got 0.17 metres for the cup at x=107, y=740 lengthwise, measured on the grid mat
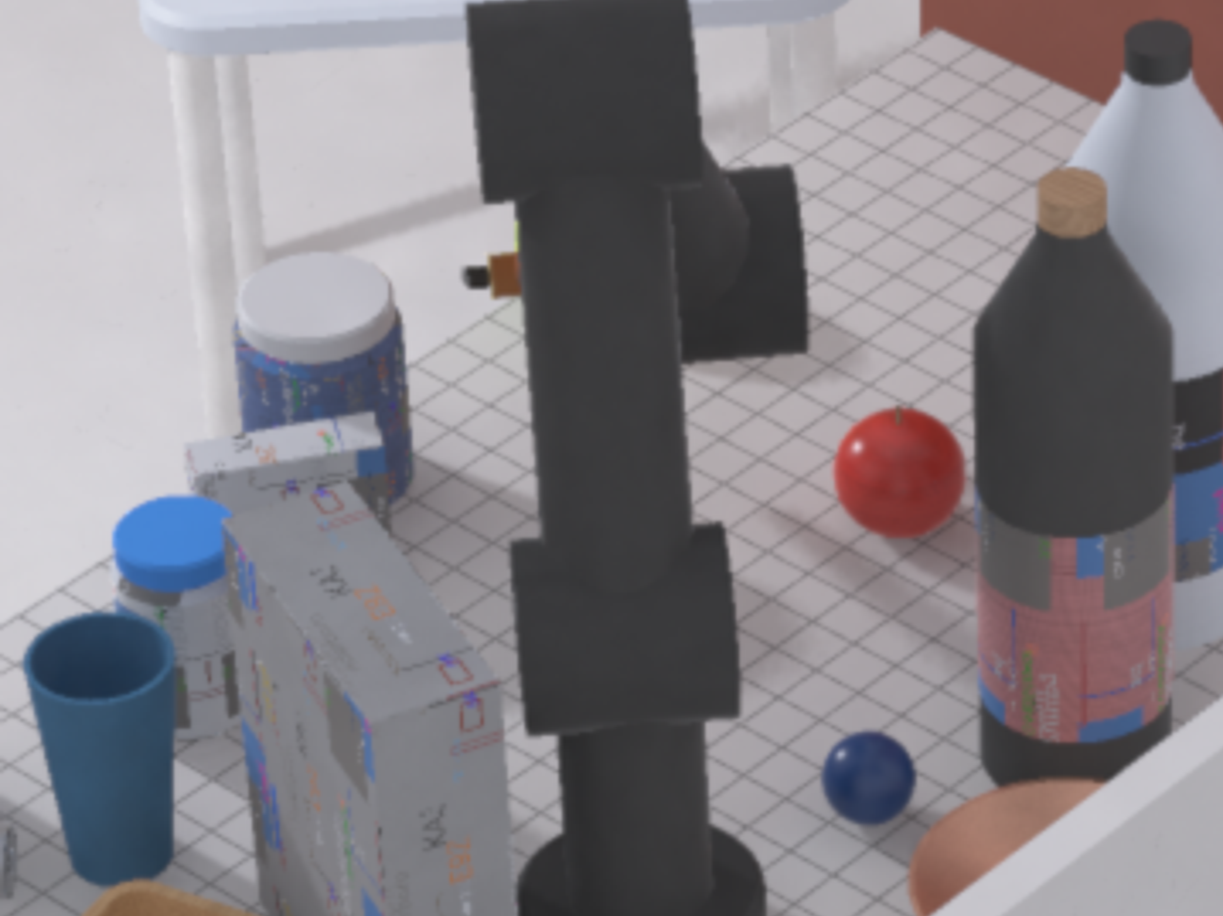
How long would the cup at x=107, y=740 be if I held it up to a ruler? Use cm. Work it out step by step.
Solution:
True size ≈ 17.0 cm (given)
There's nothing to calculate: the length is 17.0 cm.
